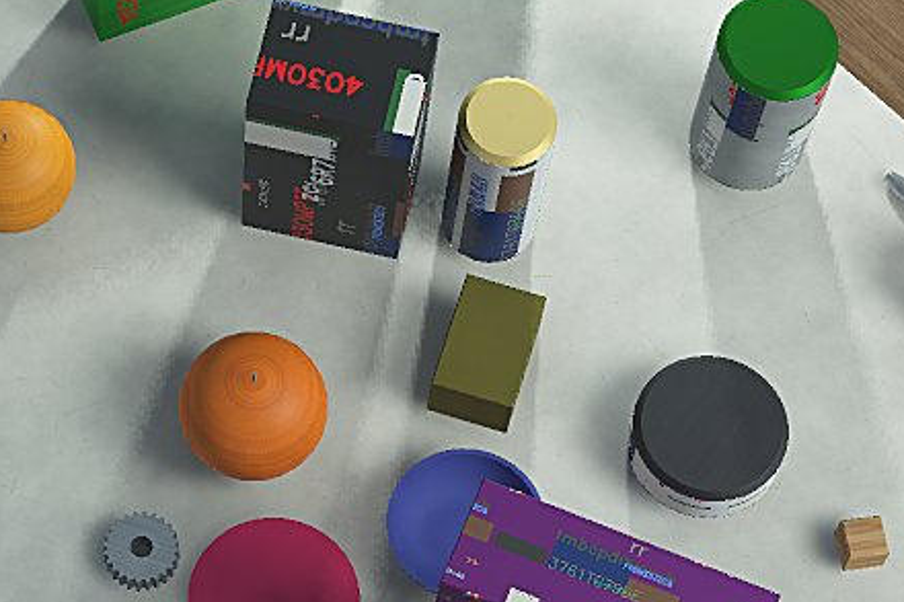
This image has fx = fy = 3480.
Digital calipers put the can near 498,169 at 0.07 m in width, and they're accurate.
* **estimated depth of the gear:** 2.54 m
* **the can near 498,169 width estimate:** 0.07 m
